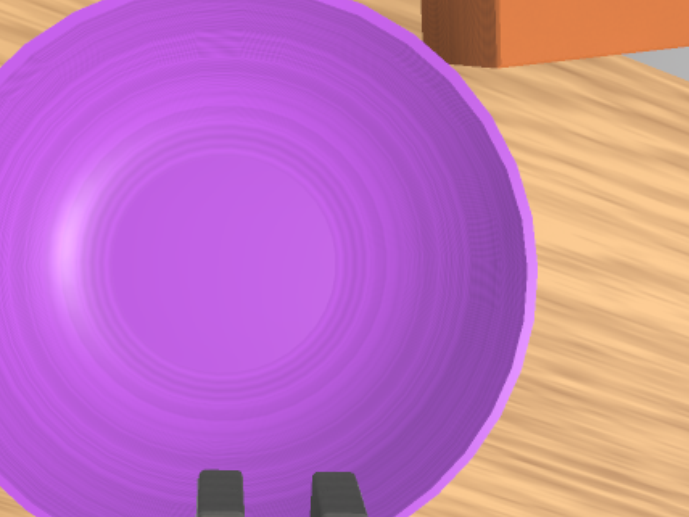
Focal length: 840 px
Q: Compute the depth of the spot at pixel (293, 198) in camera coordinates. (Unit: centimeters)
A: 27.7cm.
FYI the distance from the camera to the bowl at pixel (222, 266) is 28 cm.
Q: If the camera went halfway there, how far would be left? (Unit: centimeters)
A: 14cm.
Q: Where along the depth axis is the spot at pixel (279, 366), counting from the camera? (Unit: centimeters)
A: 29.2cm.
